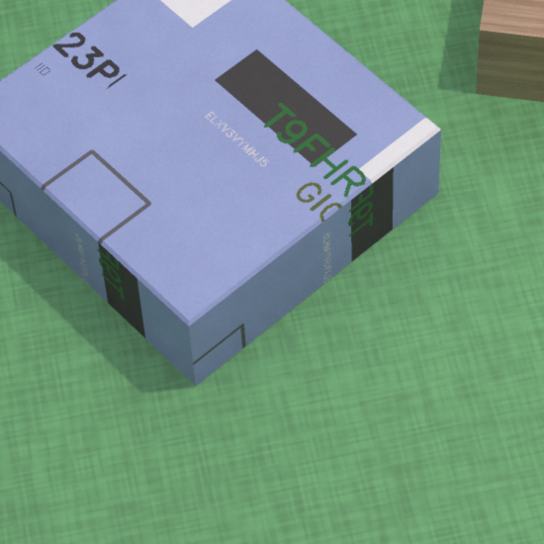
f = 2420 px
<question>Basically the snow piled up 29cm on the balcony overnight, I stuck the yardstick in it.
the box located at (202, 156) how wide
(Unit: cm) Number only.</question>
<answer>8.6</answer>
